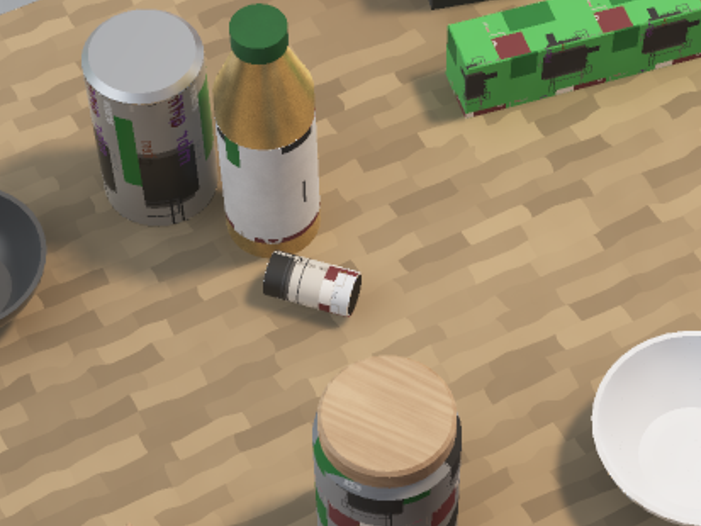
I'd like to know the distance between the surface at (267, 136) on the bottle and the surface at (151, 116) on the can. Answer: about 6.6 cm
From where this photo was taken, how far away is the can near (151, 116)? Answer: about 114.6 cm
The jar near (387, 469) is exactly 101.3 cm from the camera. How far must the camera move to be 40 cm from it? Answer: 61.3 cm
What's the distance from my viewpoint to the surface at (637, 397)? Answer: about 115.1 cm
